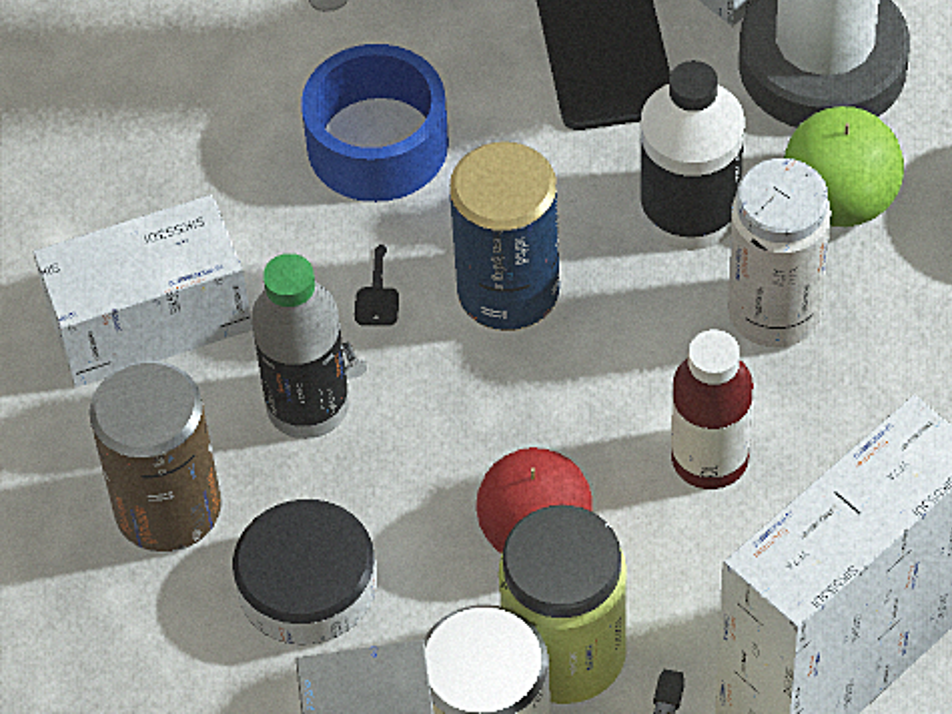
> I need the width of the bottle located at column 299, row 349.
About 0.05 m.
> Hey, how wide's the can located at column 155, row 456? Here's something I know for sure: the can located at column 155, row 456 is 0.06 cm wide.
About 0.06 m, going by the photo. Is 0.06 cm a typo?
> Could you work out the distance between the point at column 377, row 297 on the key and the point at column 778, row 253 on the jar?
About 0.28 m.
